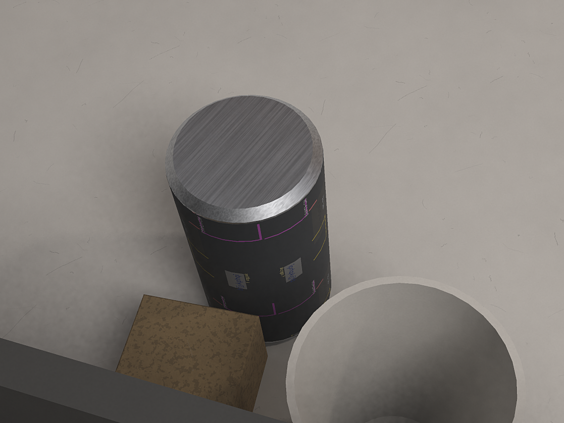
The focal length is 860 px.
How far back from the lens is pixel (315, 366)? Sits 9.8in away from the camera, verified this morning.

9.8in

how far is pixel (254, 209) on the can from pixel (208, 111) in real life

approx. 1.6in

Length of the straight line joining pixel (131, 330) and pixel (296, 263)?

approx. 2.5in

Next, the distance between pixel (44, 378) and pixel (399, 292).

approx. 4.8in

